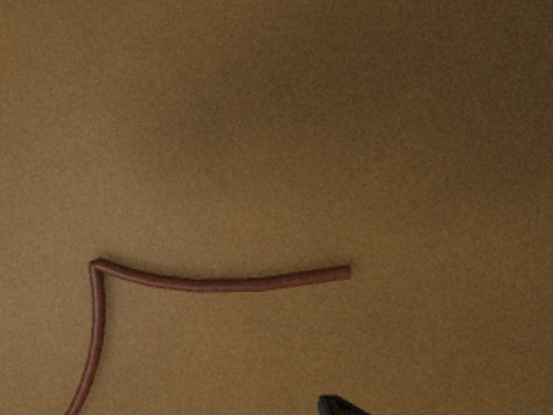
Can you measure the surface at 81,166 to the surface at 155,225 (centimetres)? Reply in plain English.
The vector from the surface at 81,166 to the surface at 155,225 has a length of 4.3 cm.
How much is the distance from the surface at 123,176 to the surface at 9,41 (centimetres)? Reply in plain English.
The surface at 123,176 and the surface at 9,41 are 7.6 cm apart.
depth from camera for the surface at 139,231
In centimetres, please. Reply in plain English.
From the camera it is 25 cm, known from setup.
The surface at 139,231 is at a depth of 25 cm.
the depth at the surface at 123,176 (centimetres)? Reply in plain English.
The distance between the lens and the surface at 123,176 is 24.3 cm.
